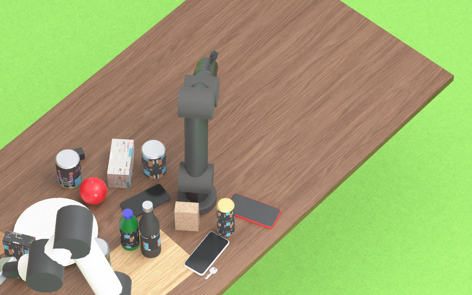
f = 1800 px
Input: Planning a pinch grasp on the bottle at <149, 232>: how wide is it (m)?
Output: 0.06 m
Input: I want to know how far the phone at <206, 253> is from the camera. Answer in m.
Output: 5.33 m
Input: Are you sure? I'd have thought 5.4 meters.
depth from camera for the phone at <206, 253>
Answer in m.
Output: 5.33 m
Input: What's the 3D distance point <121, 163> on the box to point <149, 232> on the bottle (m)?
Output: 0.32 m
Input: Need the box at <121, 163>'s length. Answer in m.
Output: 0.15 m
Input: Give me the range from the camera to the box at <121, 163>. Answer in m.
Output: 5.46 m
